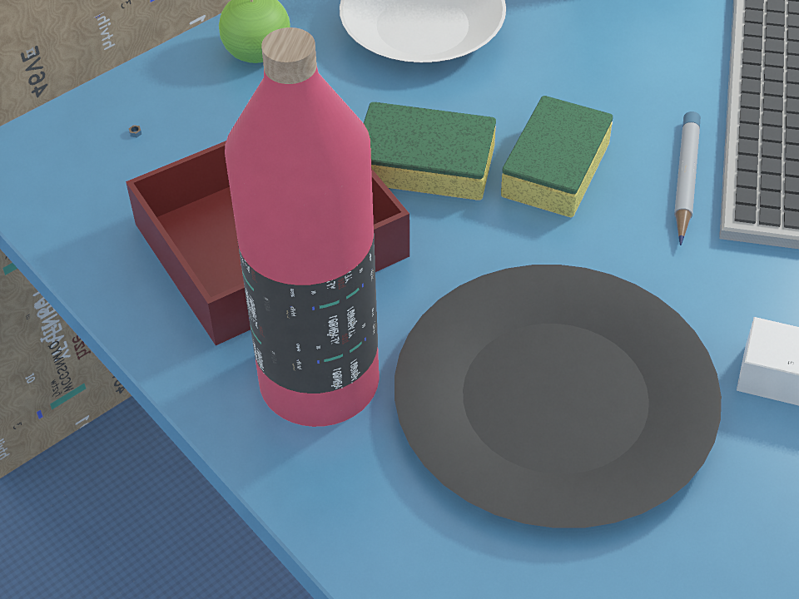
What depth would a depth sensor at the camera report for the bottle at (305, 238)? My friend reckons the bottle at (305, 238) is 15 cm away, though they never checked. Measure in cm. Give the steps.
Physical size ~ 8.6 cm
Endpoints: (236, 229), (373, 224)
Size in pixels = sqrt((373 - 236)**2 + (229 - 224)**2) = 137 px
Focal length ~ 1400 px
Depth = focal length * physical size / size in pixels = 1400 * 8.6 / 137 = 87.9 cm
